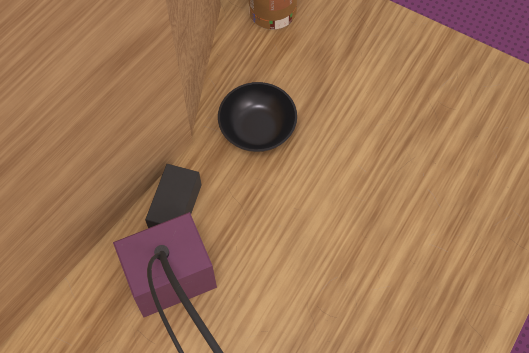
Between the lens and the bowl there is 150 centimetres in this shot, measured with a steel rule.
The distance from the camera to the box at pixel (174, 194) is 138.4 centimetres.
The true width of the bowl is 13.6 centimetres.
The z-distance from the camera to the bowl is 150 centimetres.
